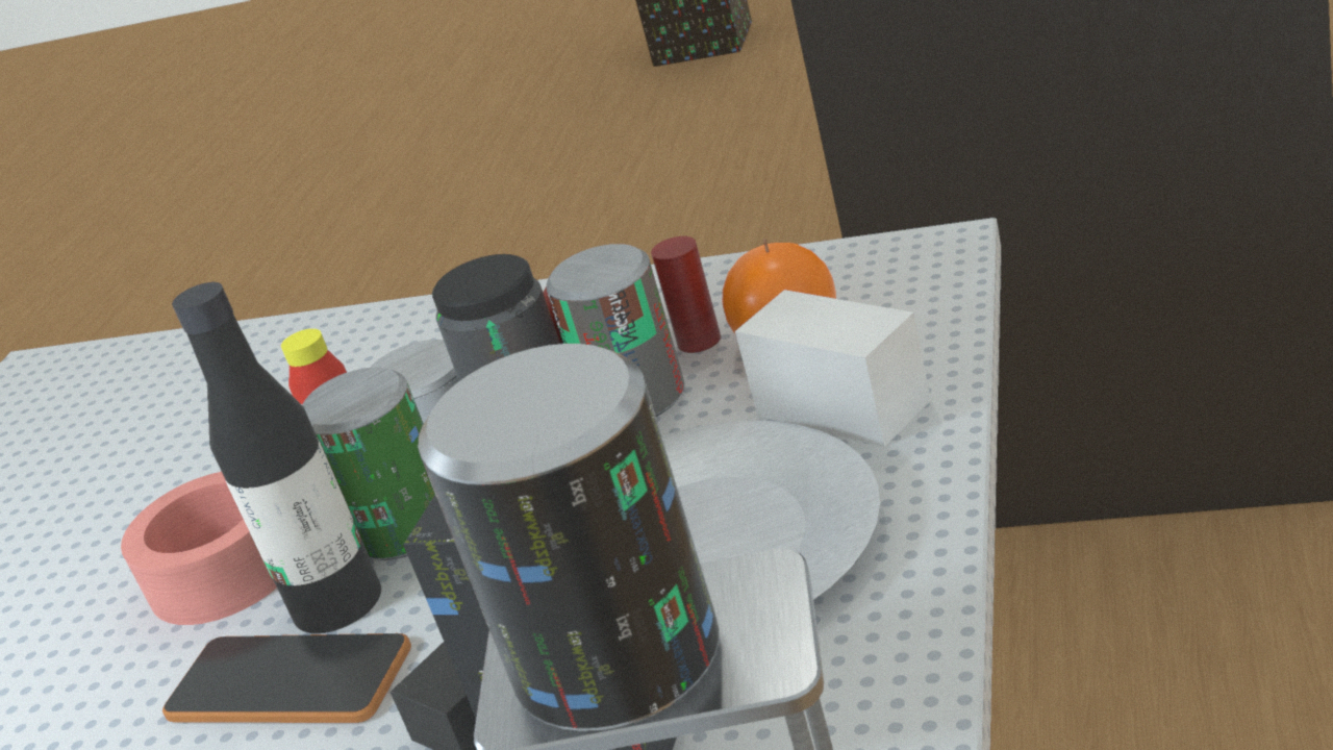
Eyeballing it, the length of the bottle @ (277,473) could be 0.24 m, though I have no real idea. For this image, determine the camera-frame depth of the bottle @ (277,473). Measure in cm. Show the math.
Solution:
Actual size ≈ 23.5 cm
Opposite edges: (192, 288), (348, 624)
Apparent size = sqrt((348 - 192)^2 + (624 - 288)^2) = 370 px
Focal length ≈ 1580 px
Distance = focal length * actual size / apparent size = 1580 * 23.5 / 370 = 100.4 cm
